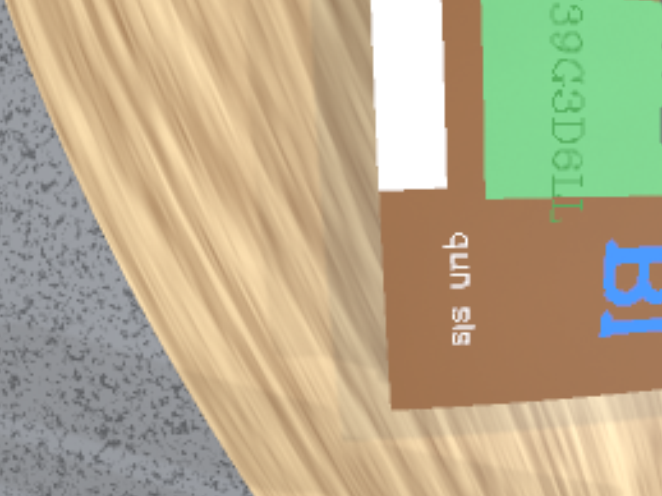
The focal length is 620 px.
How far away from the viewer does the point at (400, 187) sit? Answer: 8.7cm
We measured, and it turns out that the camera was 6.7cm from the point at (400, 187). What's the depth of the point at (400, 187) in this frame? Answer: 6.7cm
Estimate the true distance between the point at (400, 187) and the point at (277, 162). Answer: 1.6cm
